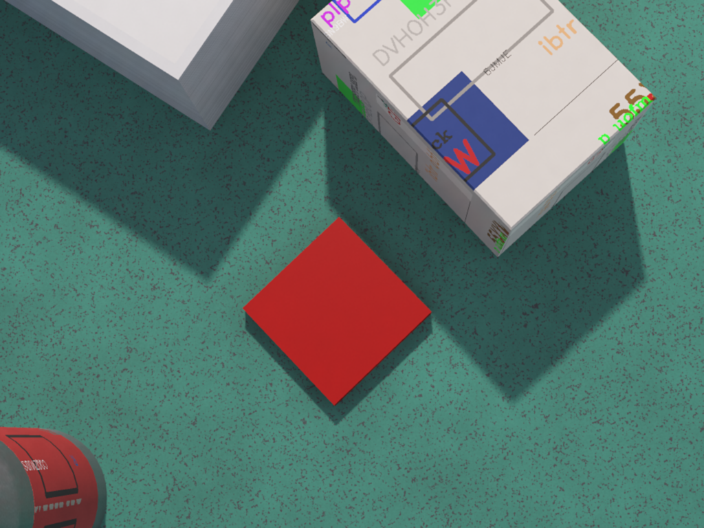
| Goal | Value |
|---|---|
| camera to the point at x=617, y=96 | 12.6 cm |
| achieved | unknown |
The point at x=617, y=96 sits 44.9 cm from the camera.
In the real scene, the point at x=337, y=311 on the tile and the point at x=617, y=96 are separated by 15 cm, point to point.
